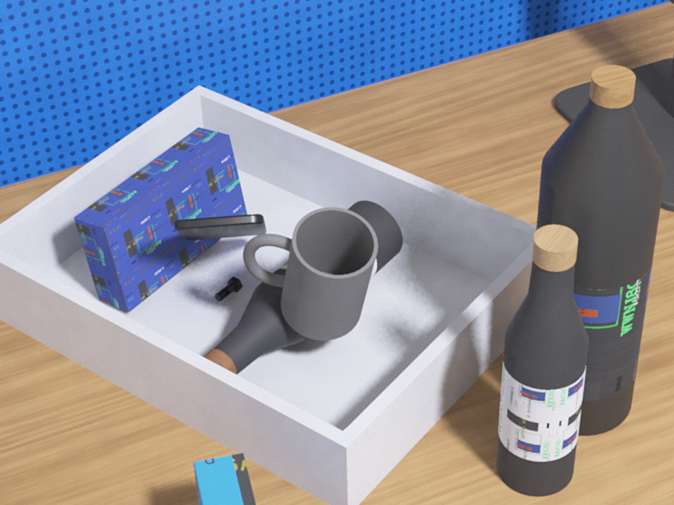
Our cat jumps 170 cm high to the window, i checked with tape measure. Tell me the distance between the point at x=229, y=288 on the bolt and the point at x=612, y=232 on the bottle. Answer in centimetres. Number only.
39.3
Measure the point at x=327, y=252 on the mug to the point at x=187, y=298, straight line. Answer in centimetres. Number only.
16.3
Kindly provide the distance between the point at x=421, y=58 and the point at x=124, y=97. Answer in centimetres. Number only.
35.8
